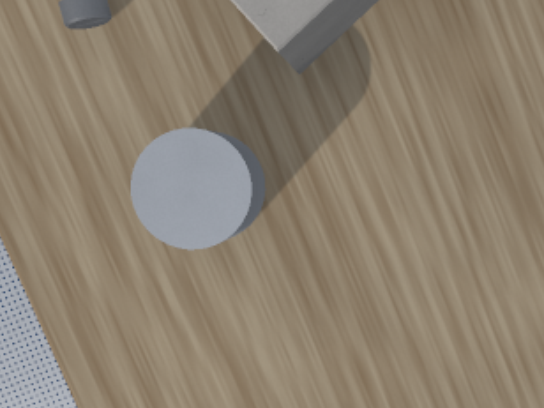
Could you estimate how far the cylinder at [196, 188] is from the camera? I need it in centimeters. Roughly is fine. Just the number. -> 26
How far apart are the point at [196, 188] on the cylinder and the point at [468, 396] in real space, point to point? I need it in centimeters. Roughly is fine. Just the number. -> 12
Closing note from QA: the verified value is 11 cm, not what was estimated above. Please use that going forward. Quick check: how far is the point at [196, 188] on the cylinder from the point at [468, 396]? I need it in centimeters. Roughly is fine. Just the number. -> 11
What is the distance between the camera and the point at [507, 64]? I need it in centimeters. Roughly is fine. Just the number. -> 26
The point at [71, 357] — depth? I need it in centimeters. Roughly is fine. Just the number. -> 28
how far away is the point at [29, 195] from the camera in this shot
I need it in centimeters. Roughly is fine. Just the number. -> 28
